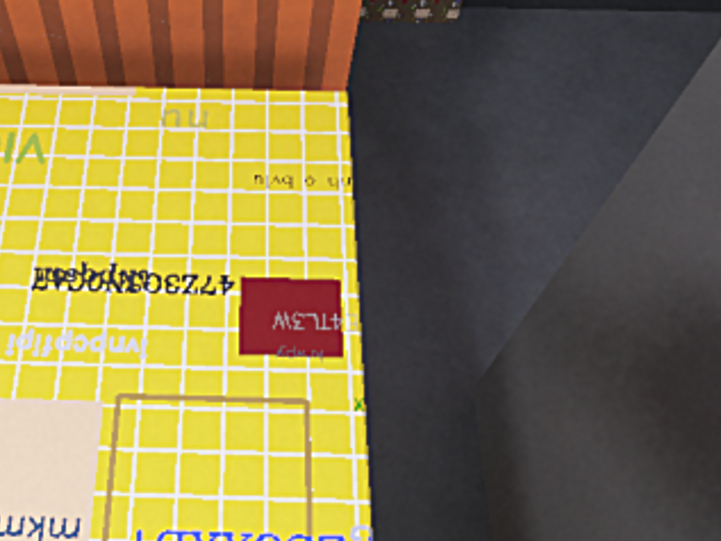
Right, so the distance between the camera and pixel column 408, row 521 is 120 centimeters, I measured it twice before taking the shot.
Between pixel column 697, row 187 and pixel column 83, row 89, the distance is 44.7 centimeters.
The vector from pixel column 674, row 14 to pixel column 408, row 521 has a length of 102.2 centimeters.
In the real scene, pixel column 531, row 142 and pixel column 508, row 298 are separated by 28.7 centimeters, point to point.
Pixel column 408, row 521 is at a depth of 120 centimeters.
